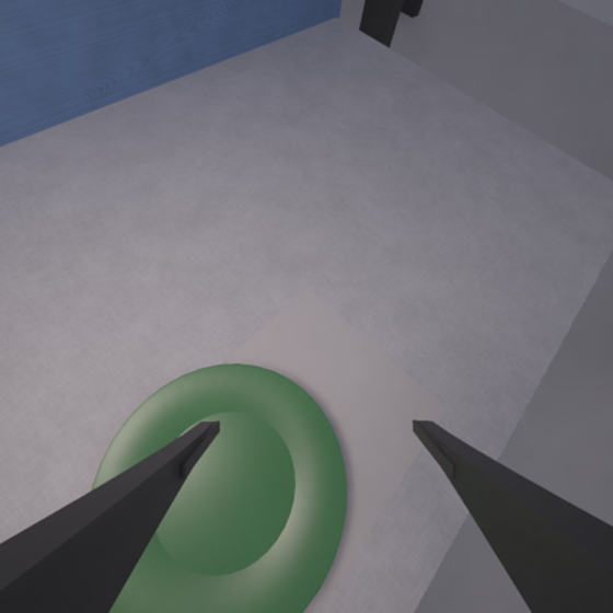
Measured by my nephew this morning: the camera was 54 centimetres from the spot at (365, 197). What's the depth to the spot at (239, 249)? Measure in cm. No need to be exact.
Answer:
46 centimetres
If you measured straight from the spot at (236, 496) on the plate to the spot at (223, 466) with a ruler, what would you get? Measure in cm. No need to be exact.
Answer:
3 centimetres
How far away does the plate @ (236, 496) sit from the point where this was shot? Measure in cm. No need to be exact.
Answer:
32 centimetres
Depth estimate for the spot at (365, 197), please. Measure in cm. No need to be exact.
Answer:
54 centimetres
